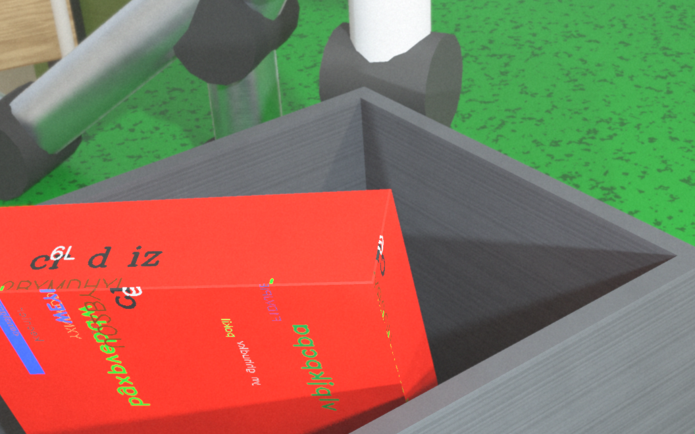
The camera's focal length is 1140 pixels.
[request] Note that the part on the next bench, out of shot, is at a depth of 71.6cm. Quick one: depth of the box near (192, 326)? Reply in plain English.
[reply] Maybe 51.7cm.
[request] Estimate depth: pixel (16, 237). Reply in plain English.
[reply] Somewhere near 54.8cm.
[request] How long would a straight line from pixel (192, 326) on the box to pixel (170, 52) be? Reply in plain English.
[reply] ~58.5cm
